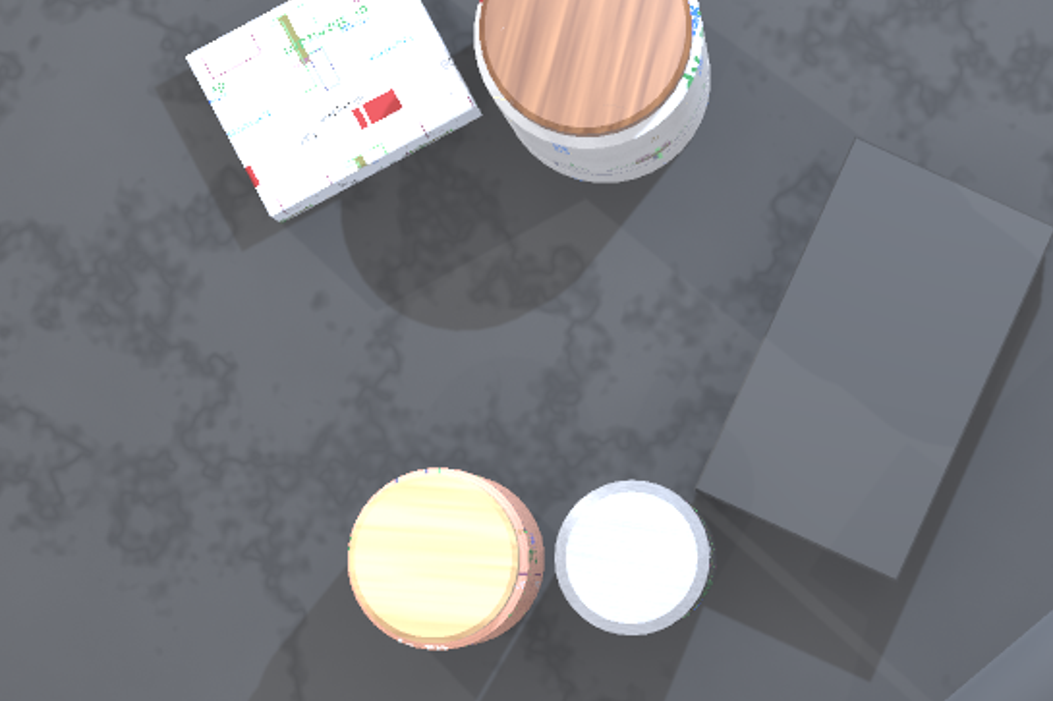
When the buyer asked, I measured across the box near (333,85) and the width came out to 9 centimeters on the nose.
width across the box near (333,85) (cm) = 9
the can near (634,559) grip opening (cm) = 6
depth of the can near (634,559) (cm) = 151
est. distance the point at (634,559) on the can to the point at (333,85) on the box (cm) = 25
